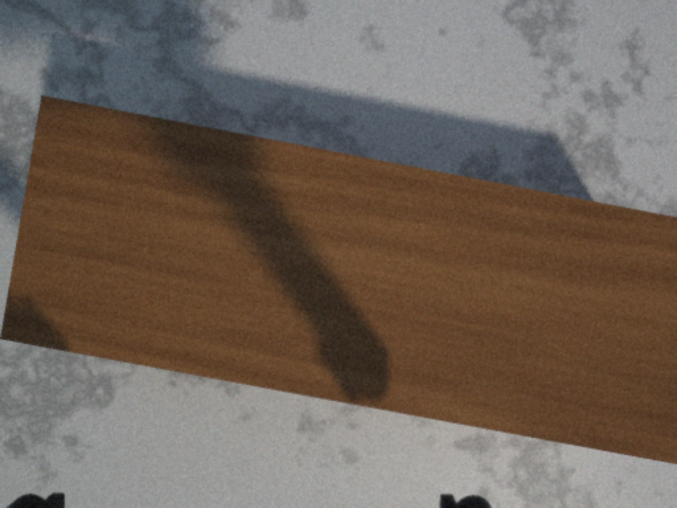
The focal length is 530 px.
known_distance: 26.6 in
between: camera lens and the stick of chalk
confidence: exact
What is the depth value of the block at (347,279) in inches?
around 5 in
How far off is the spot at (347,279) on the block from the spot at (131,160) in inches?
around 2.3 in
